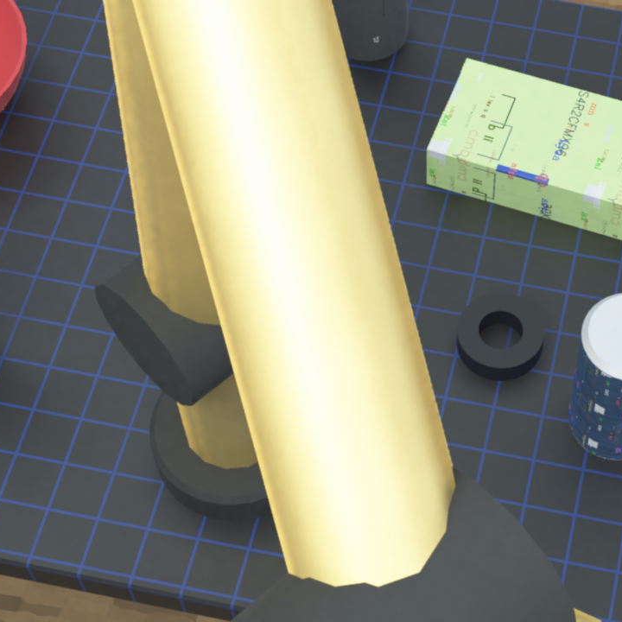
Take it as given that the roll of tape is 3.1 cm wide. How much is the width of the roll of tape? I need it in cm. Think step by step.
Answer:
Real size ~ 3.1 cm (your figure)
So the width is 3.1 cm.
